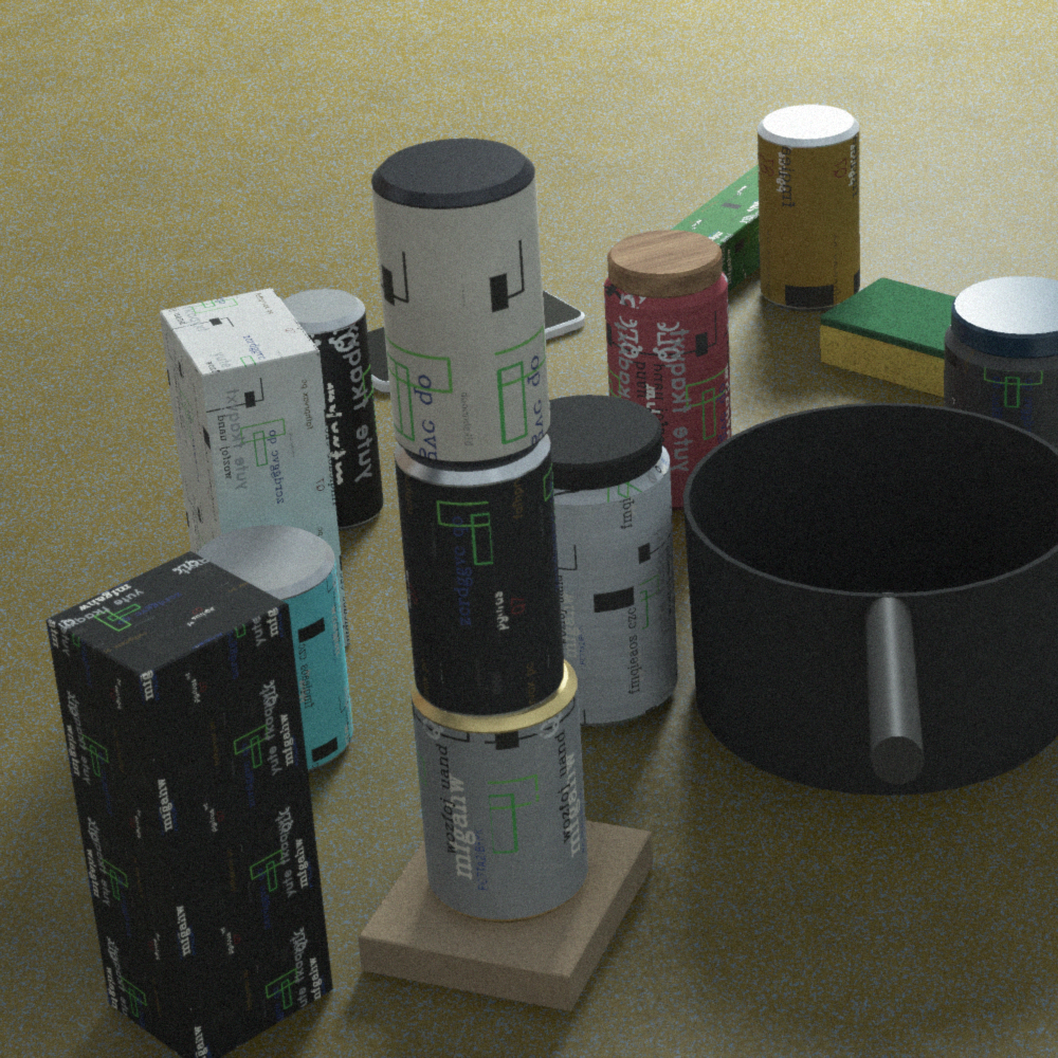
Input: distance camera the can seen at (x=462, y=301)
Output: 113.3 cm
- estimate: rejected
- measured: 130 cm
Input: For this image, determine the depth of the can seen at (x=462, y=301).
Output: 130 cm
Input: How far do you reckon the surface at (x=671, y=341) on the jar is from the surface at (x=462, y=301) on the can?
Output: 53.9 cm
